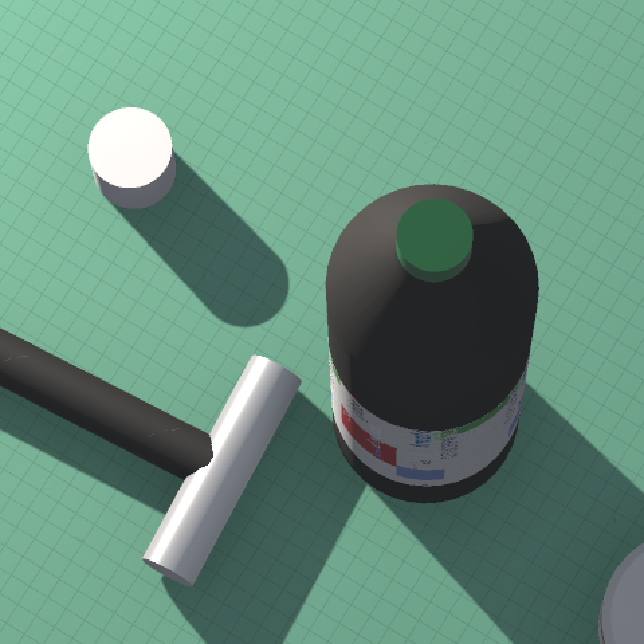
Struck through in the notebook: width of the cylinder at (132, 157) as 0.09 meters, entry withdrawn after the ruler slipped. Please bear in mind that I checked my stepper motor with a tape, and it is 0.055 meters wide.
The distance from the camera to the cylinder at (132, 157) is 1.77 meters.
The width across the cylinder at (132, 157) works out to 0.04 meters.
